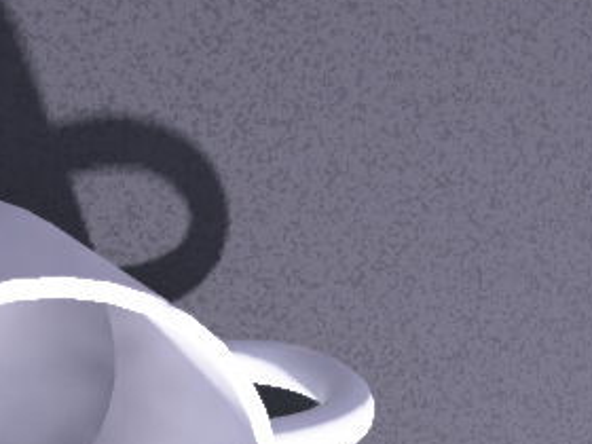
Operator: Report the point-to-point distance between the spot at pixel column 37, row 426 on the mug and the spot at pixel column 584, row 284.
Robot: Just about 16.9 cm.
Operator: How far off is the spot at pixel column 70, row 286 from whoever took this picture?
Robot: Looks like 14 cm.
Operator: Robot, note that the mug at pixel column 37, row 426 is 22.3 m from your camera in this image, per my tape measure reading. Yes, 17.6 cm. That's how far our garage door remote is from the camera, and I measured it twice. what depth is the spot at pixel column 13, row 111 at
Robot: Somewhere near 21.2 cm.
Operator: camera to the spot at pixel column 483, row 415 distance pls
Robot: The spot at pixel column 483, row 415 sits about 29.6 cm away.
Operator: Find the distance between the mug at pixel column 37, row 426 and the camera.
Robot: About 22.3 cm, going by the photo. Is 22.3 m a typo?
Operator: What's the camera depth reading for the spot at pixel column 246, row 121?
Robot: The spot at pixel column 246, row 121 sits about 24.1 cm away.
